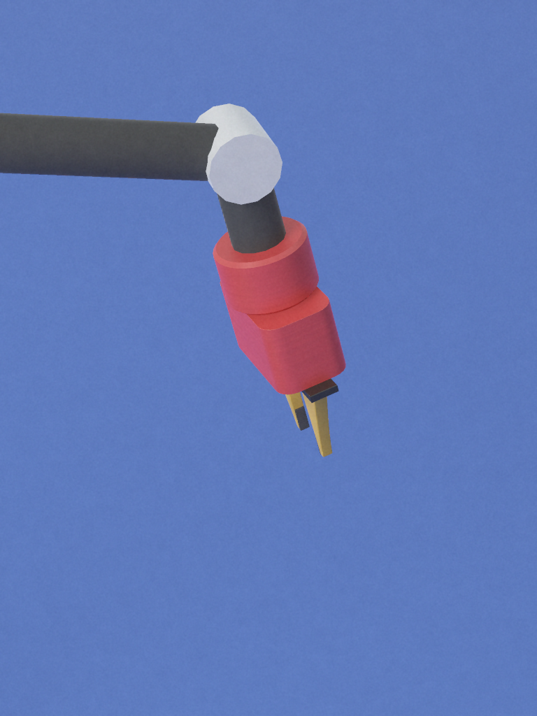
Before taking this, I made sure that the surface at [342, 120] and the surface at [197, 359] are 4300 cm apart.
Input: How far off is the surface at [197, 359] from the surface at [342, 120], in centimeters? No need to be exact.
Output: 4300 cm can't be right. It looks like about 70 cm.
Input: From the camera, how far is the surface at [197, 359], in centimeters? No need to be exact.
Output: around 218 cm
